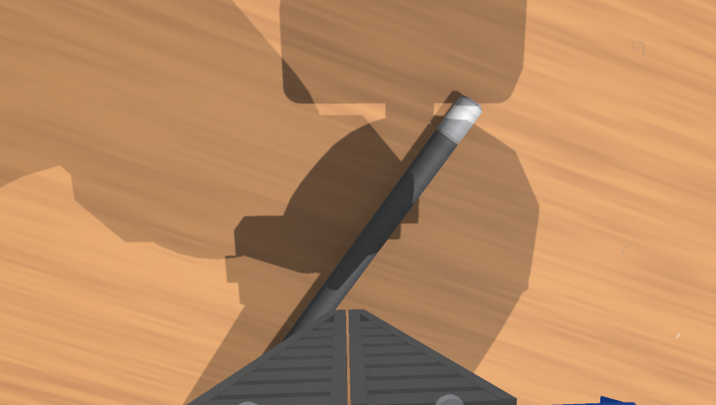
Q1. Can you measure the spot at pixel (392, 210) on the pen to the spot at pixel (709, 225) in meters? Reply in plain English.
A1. A string stretched from the spot at pixel (392, 210) on the pen to the spot at pixel (709, 225) would measure 0.113 m.

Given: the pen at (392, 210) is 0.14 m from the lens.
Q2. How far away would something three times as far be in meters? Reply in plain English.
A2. Going by the figure you gave, it's 0.42 m.

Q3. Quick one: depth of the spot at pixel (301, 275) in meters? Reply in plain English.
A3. The spot at pixel (301, 275) sits 0.154 m from the camera.

